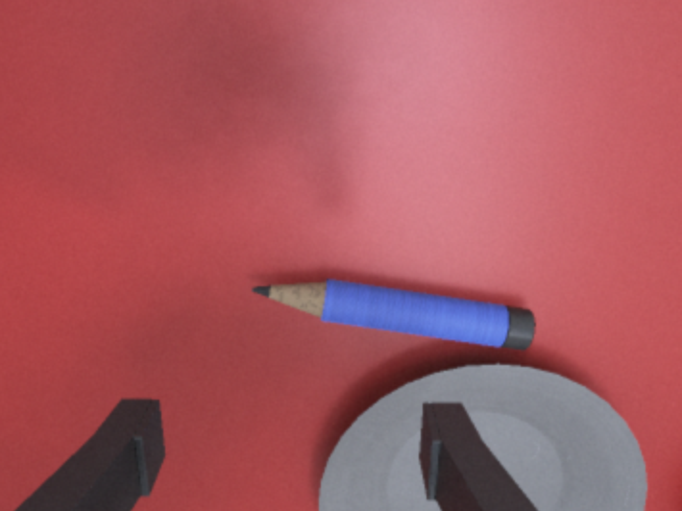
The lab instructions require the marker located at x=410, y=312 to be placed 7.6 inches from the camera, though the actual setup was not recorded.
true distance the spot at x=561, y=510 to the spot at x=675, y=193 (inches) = 6.5
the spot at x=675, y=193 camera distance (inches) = 10.3
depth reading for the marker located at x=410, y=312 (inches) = 10.2
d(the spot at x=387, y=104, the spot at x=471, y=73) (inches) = 1.4
